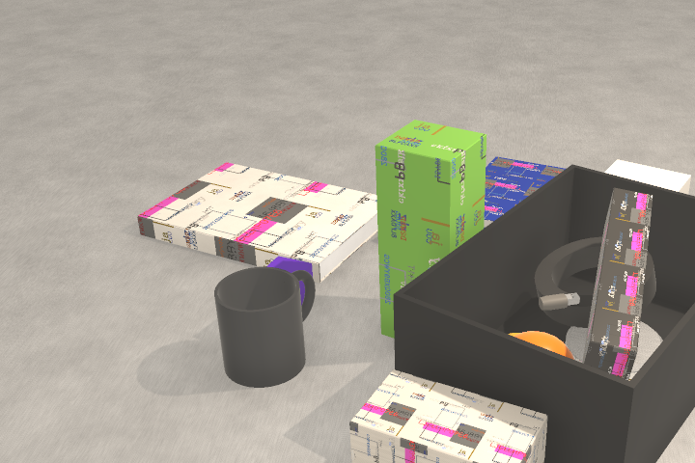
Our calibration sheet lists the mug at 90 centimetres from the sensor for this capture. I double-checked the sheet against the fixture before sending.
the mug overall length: 12.7 centimetres
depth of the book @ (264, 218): 120.2 centimetres
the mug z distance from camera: 90 centimetres
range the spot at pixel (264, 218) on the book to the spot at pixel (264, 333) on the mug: 32.8 centimetres
